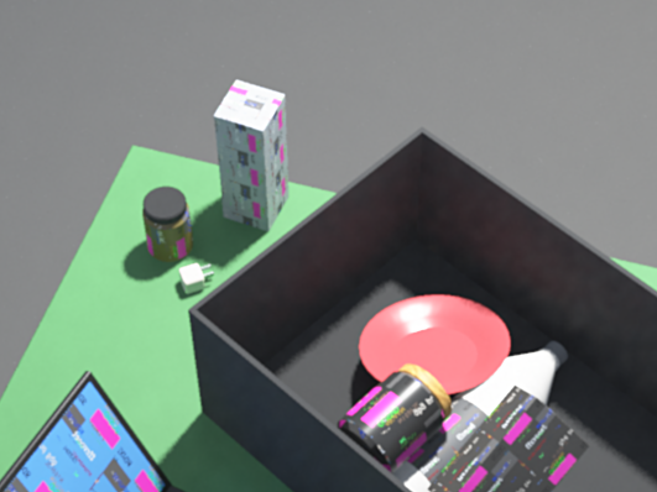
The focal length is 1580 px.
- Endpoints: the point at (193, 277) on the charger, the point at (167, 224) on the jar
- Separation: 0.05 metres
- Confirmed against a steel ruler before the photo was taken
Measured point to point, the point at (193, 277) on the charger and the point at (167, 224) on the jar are 0.05 metres apart.
